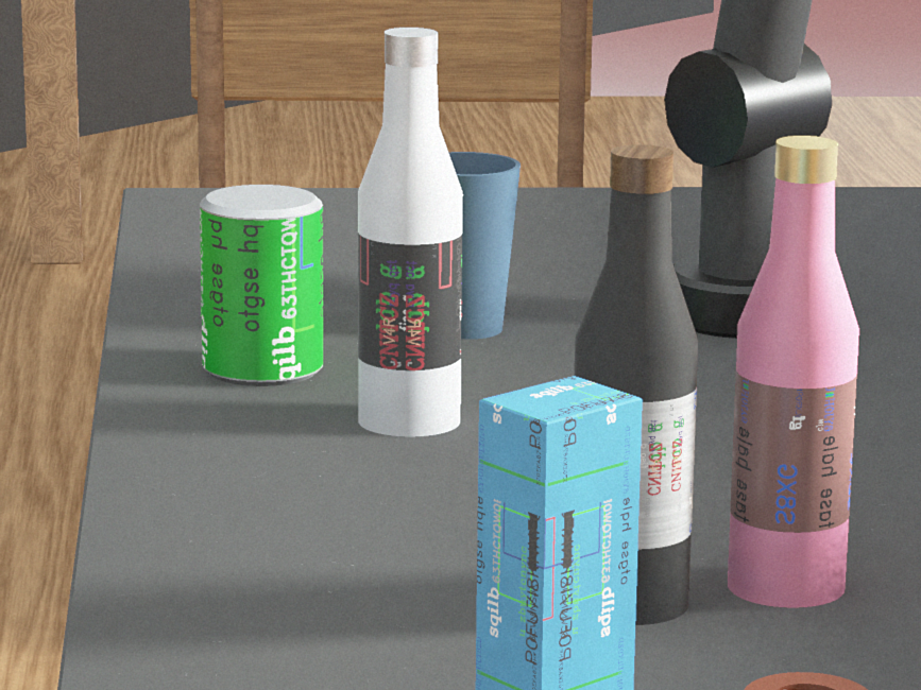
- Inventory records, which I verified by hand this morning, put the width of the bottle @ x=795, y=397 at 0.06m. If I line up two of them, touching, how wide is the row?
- 0.12m
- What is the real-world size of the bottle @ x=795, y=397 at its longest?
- around 0.24m
